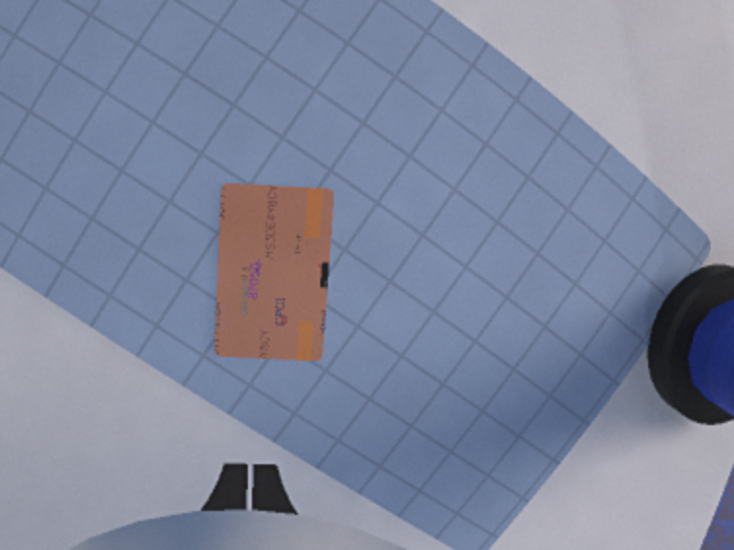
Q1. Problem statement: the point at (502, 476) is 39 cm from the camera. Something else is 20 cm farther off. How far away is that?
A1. That would be 59 cm.

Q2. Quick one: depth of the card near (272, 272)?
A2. That's 35 cm.

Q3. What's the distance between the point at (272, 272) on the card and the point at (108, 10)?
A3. It comes to 15.1 cm.

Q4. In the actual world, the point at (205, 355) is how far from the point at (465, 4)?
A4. Straight line: 21.7 cm.

